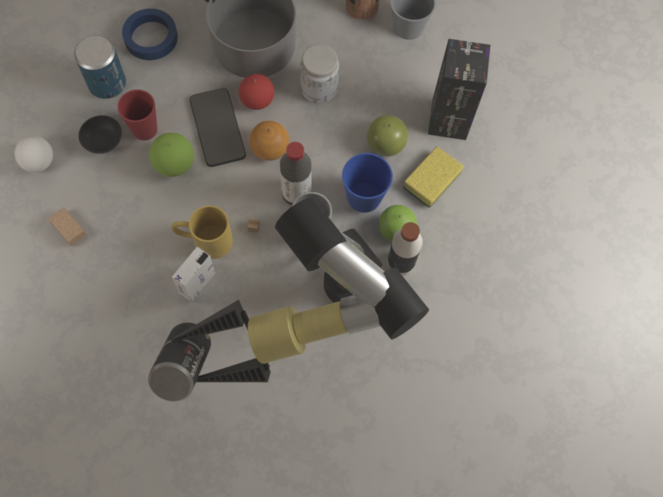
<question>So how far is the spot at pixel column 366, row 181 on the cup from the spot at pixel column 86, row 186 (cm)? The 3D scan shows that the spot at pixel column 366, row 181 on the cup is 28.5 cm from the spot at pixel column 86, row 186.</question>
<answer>28.5 cm.</answer>
